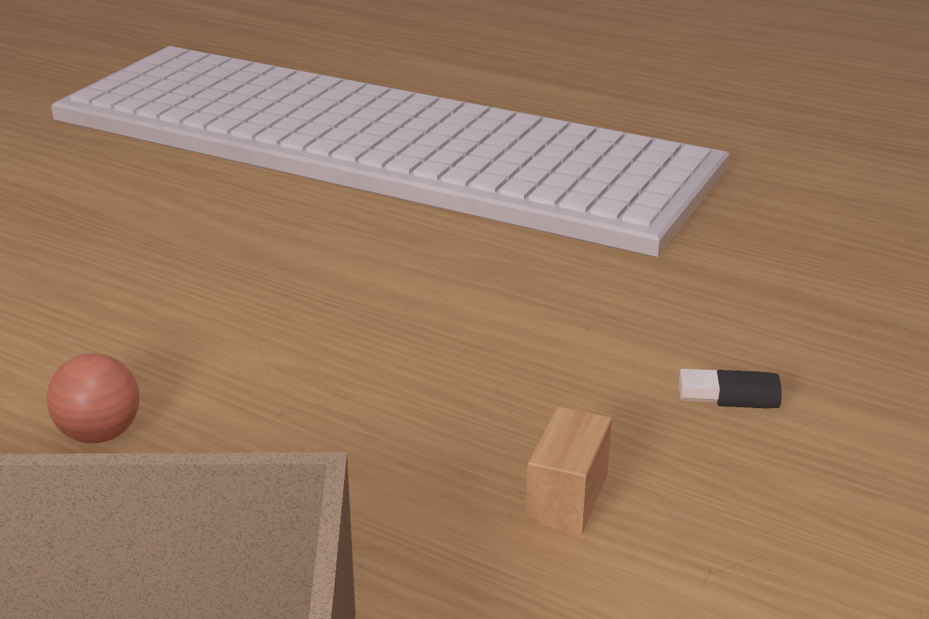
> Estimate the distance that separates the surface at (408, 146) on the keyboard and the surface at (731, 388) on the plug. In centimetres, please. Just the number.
30.5
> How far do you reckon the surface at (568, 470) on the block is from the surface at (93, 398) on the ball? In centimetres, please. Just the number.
20.5
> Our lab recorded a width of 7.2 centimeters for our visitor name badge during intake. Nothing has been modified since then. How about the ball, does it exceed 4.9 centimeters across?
Nope.
